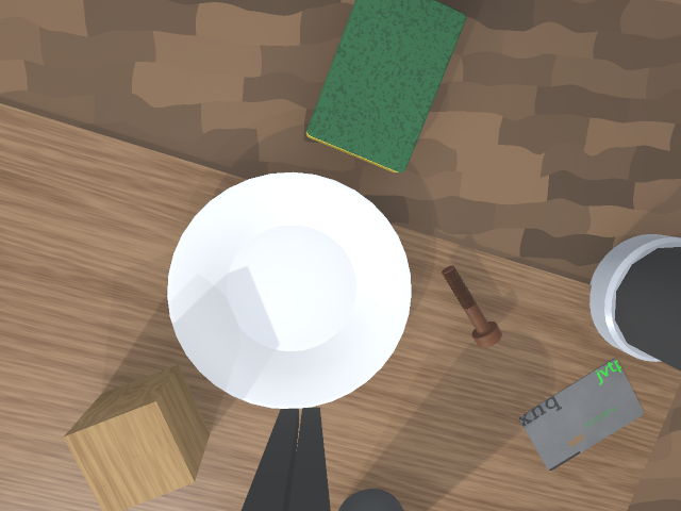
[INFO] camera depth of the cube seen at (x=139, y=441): 28cm.
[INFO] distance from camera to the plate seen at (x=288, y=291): 32cm.
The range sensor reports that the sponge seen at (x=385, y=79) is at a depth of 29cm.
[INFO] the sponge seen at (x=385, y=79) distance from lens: 29cm.
